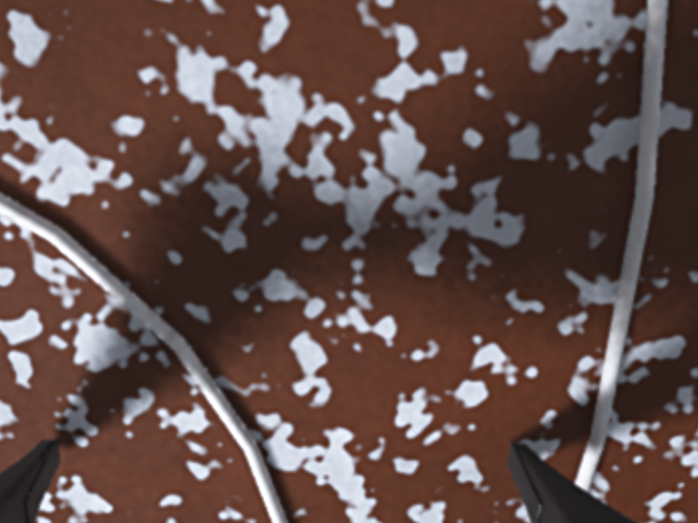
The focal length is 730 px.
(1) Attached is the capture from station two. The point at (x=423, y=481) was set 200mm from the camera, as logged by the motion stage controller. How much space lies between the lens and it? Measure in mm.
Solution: 200mm
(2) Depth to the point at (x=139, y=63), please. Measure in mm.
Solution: 155mm
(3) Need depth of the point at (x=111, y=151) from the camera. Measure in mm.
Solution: 161mm
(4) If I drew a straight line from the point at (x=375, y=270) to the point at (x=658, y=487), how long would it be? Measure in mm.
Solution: 103mm
